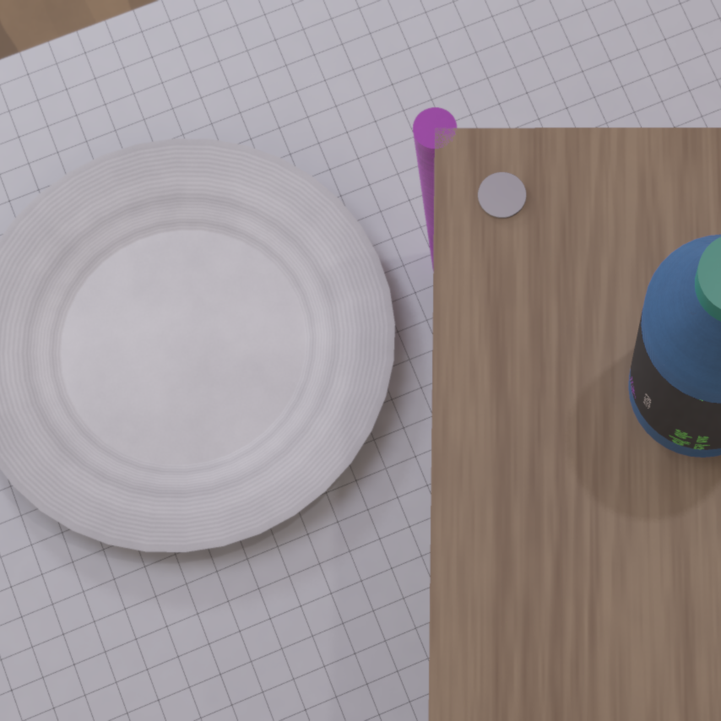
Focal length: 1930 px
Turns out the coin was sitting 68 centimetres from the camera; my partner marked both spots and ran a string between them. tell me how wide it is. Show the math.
Depth ≈ 68.0 cm (from the question)
Edge pixels: (478, 195), (525, 195)
Size in the image = 525 − 478 = 47 px
Real size = depth × size in the image ÷ focal length = 68.0 × 47 ÷ 1930 = 1.7 cm
